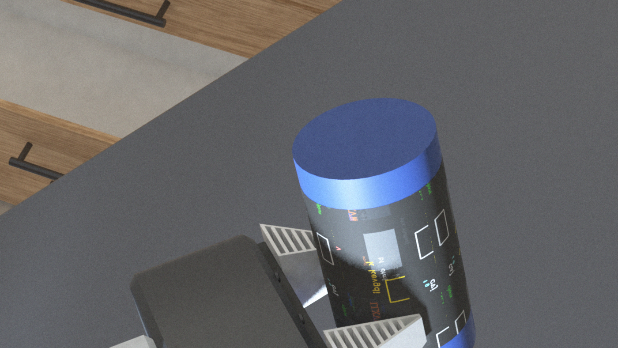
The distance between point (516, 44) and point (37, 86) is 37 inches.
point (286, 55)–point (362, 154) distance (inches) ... 22.3
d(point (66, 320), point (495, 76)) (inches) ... 14.5
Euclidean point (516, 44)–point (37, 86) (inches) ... 37
